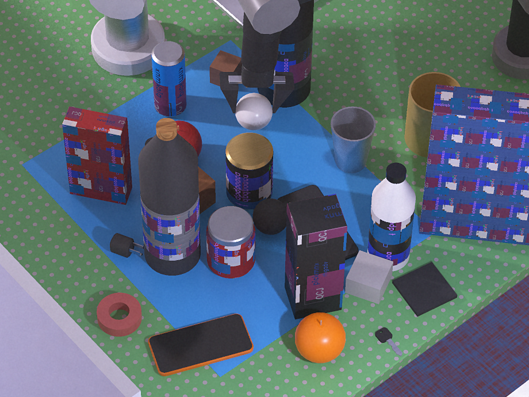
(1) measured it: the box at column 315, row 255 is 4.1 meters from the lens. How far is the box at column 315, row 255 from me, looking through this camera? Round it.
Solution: 4.1 meters
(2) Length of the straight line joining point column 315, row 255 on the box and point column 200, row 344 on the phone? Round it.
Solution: 0.3 meters
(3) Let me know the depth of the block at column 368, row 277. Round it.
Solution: 4.3 meters
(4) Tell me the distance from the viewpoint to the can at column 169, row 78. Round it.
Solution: 4.5 meters
